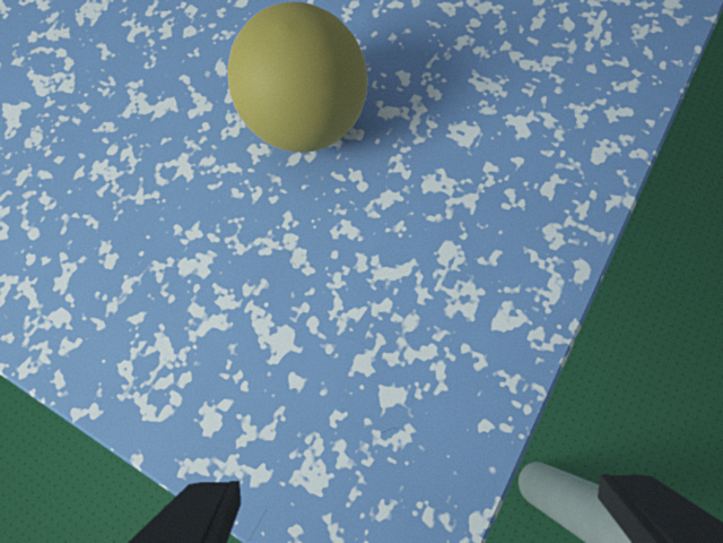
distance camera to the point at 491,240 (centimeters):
20.6
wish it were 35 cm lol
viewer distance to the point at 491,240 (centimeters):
20.6
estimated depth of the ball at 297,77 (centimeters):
17.2
